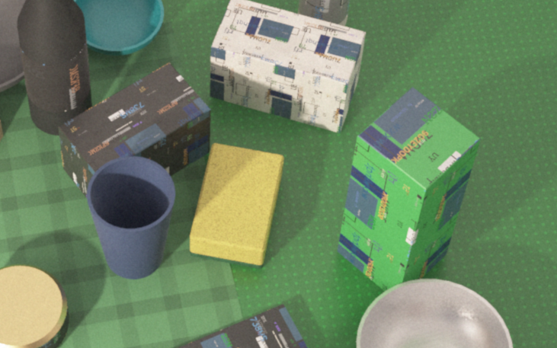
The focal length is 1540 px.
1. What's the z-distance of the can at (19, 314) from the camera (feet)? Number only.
4.3
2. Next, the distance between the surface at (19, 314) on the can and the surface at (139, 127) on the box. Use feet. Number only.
0.7
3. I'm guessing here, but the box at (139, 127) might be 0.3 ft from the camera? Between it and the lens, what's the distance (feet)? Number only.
4.5
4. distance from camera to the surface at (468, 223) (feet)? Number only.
4.7
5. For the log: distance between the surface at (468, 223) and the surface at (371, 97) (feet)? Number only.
0.5
